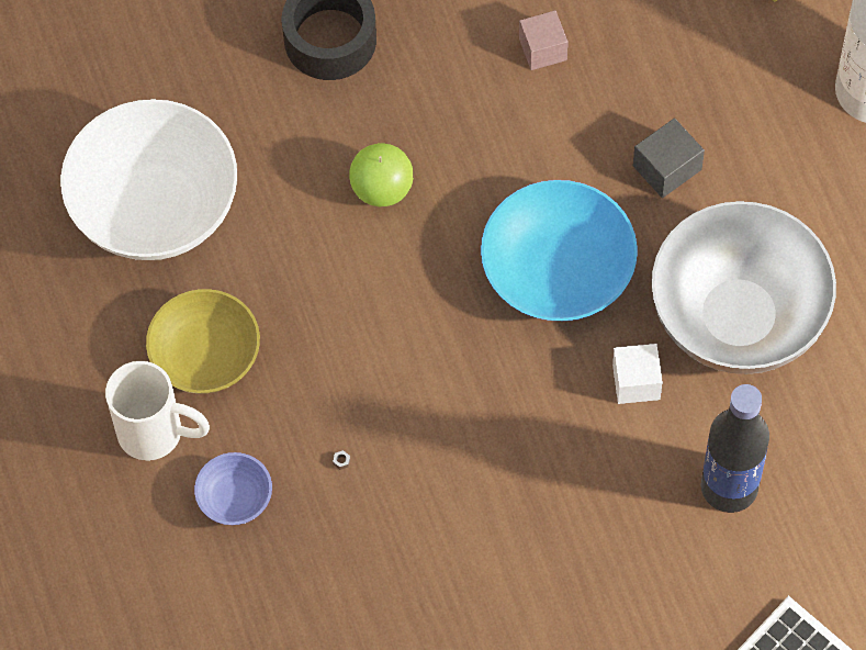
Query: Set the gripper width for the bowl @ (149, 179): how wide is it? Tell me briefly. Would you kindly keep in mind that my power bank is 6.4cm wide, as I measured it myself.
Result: The bowl @ (149, 179) has a width of 18cm.
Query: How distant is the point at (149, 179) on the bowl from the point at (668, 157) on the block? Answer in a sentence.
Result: A string stretched from the point at (668, 157) on the block to the point at (149, 179) on the bowl would measure 56cm.
